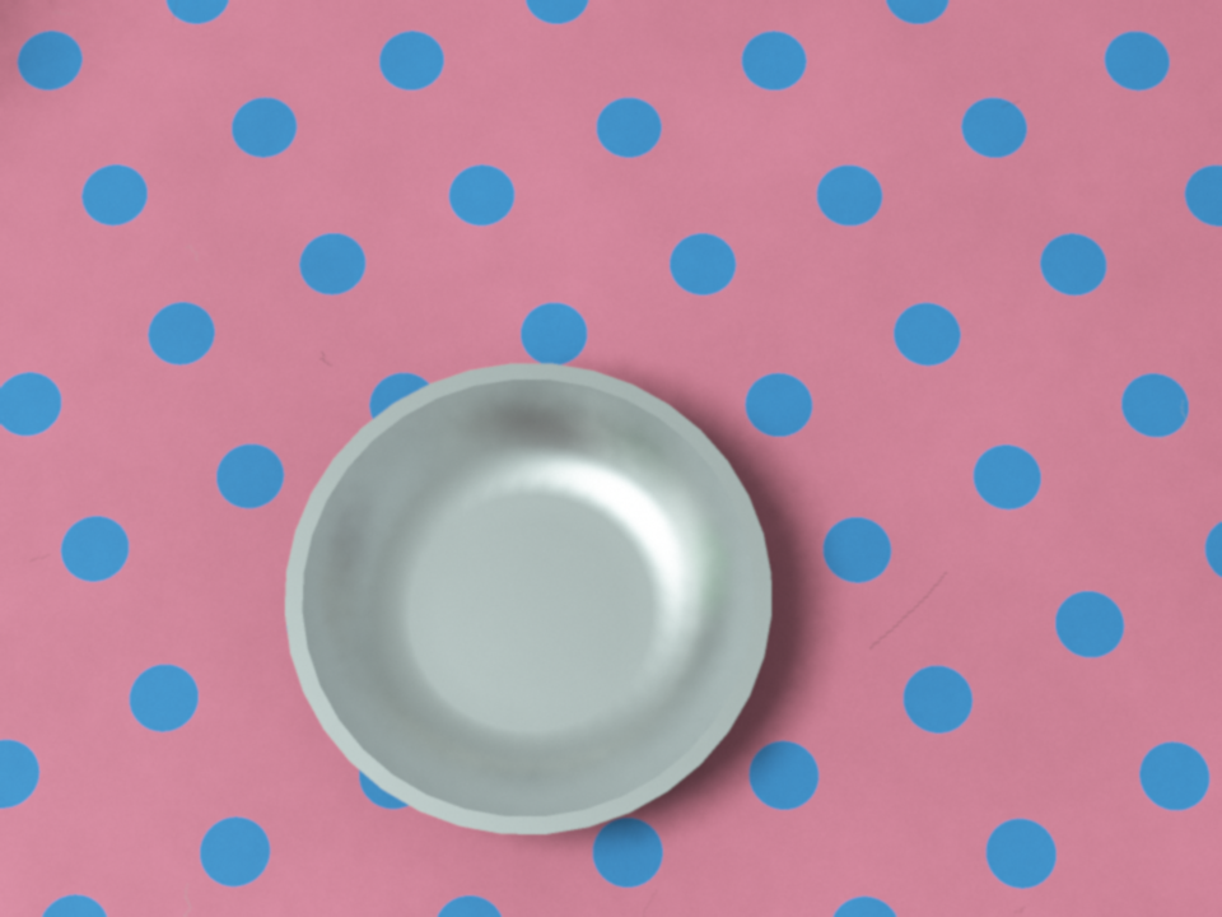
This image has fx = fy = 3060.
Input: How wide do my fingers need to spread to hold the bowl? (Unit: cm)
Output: ~8.4 cm.
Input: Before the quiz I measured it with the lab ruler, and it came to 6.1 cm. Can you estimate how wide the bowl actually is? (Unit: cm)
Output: 6.1 cm.
